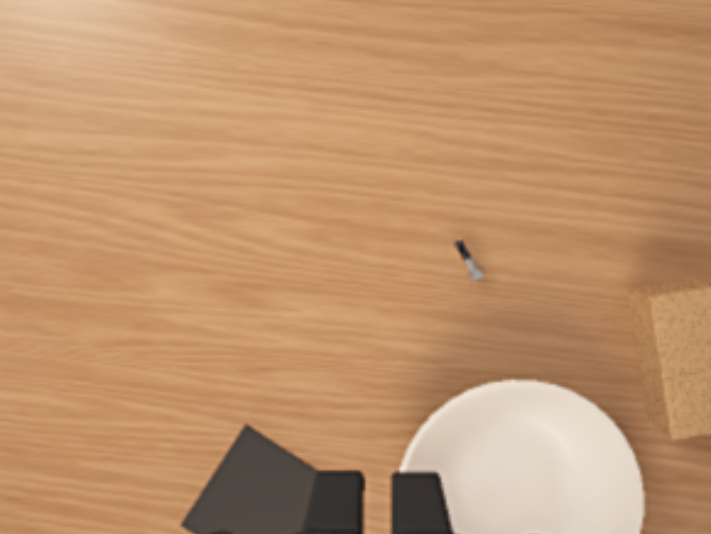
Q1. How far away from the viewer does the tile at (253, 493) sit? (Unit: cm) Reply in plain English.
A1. Estimated at 40.7 centimeters.

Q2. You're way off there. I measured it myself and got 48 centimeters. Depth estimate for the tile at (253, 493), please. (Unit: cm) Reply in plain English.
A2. It's 48 centimeters.

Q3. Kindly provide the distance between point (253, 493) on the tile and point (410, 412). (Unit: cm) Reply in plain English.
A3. Straight line: 12.7 centimeters.

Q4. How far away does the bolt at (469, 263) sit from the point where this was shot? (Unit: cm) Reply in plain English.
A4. 45.4 centimeters from the camera.

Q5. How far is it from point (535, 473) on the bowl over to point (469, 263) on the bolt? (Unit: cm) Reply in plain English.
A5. I get 15.8 centimeters.

